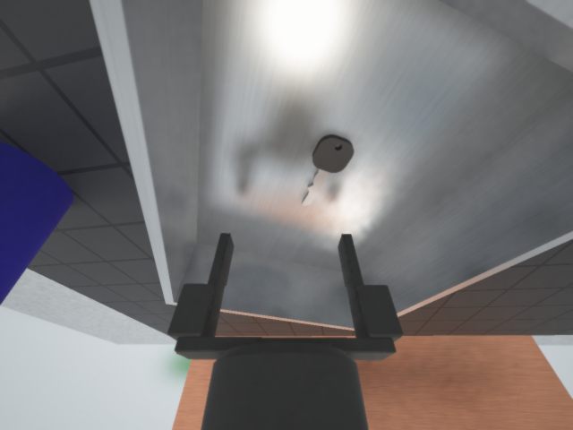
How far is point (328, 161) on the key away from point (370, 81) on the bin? Just about 4.2 cm.
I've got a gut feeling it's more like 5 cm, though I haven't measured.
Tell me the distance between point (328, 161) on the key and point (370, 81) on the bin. Looks like 4.2 cm.
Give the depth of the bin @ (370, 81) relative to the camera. 9.8 cm.
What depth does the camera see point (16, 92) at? I'd say 11 cm.
